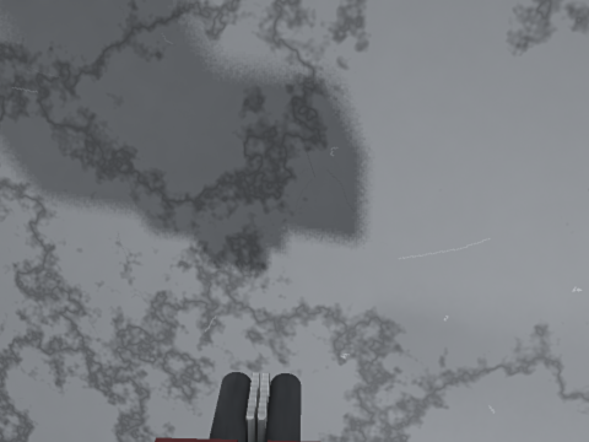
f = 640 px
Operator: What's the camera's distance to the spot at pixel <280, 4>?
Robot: 20.8 centimetres
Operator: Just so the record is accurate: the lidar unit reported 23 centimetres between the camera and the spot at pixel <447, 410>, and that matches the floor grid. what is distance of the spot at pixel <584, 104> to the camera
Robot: 19.8 centimetres
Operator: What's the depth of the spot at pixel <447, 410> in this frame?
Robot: 23 centimetres
